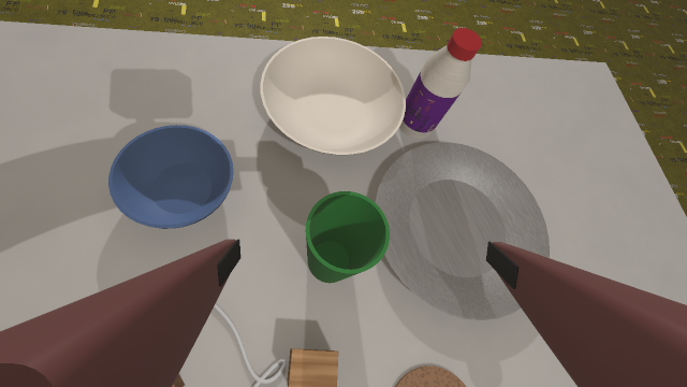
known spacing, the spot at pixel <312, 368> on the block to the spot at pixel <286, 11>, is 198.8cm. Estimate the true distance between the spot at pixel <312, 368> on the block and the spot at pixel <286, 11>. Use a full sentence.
The vector from the spot at pixel <312, 368> on the block to the spot at pixel <286, 11> has a length of 198.8cm.
